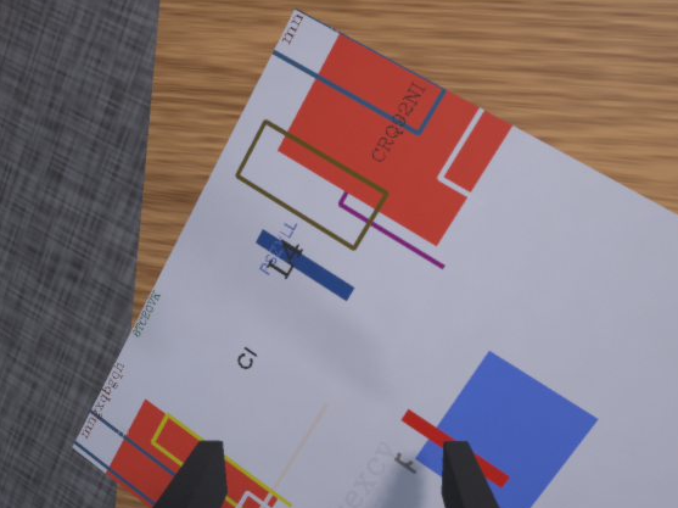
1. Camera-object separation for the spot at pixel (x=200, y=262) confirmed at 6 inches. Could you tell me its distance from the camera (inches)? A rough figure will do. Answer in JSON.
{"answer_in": 6}
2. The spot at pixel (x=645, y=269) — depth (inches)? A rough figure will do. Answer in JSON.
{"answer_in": 5}
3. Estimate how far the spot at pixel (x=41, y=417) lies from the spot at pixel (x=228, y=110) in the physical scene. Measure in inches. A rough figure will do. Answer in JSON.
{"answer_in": 6}
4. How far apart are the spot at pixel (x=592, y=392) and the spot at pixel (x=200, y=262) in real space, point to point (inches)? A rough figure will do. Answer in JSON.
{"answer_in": 5}
